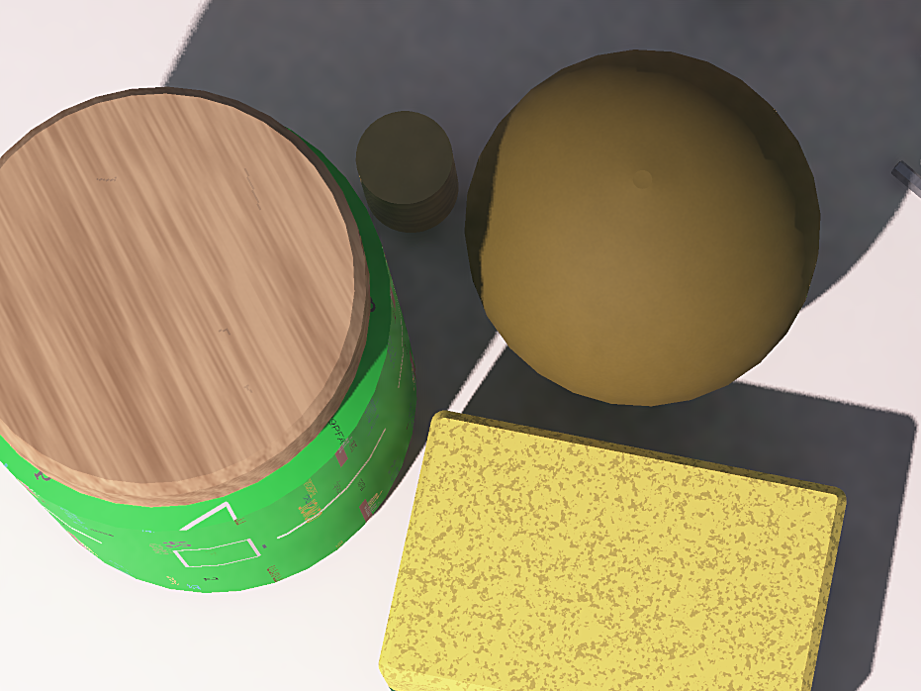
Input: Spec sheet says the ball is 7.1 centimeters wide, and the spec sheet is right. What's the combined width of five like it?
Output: 35.5 centimeters
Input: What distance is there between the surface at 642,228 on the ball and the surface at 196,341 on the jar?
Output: 9.2 centimeters
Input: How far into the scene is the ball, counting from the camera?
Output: 65.9 centimeters
